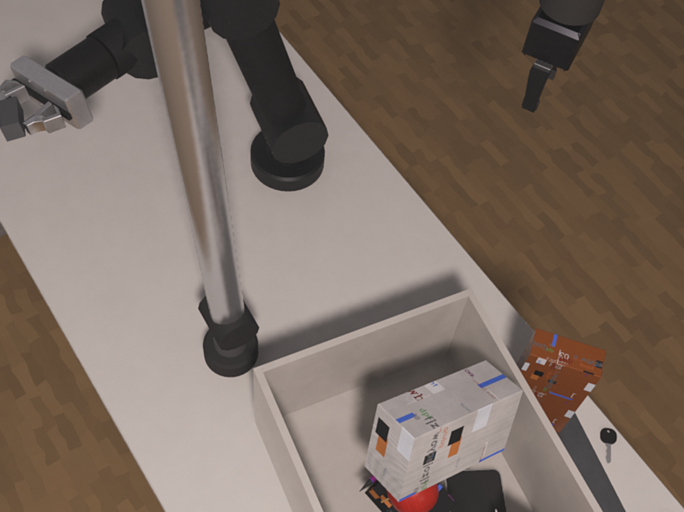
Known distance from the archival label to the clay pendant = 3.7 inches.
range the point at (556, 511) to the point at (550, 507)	0.5 inches.
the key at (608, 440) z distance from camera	49.4 inches.
